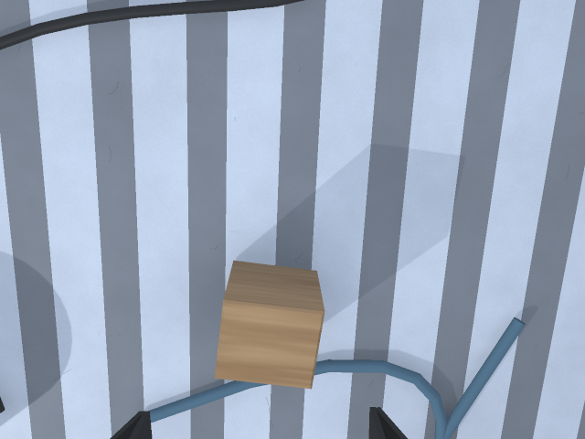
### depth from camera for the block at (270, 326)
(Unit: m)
Around 0.23 m.

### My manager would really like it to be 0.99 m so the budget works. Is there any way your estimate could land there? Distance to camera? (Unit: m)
Around 0.23 m.

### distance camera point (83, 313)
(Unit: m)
Around 0.28 m.

